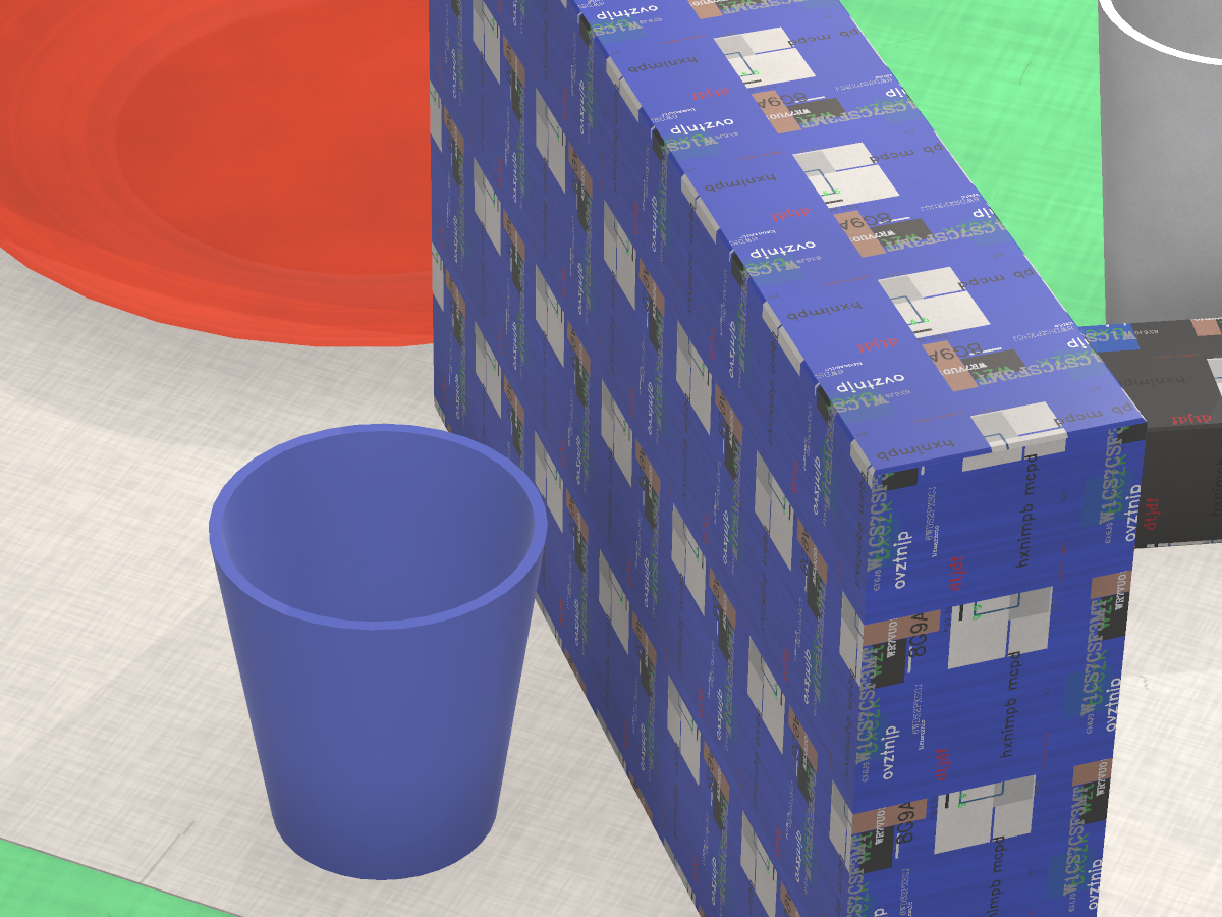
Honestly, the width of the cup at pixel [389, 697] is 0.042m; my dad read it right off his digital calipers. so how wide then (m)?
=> 0.042
